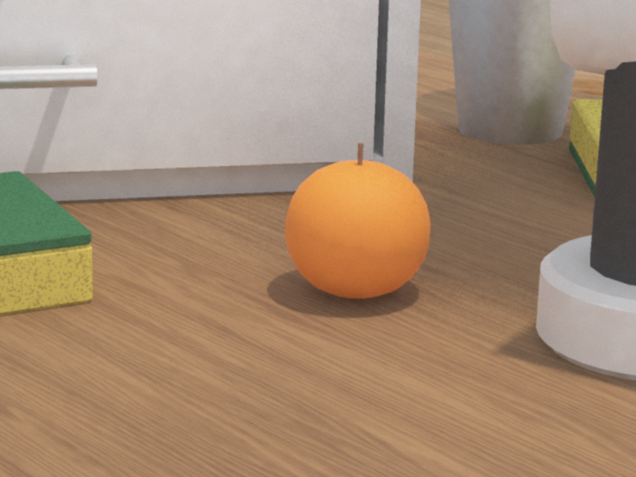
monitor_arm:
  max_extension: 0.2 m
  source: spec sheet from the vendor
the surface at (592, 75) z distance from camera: 2.71 m
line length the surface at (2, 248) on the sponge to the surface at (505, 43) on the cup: 0.39 m
